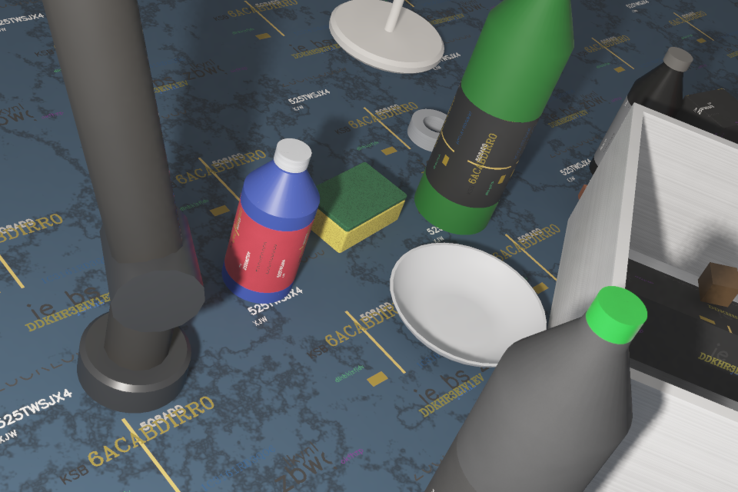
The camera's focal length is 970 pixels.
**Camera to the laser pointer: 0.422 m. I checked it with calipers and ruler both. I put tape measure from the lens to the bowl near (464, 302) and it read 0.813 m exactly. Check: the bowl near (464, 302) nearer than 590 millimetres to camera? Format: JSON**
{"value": false}

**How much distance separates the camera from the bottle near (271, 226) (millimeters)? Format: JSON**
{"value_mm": 698}

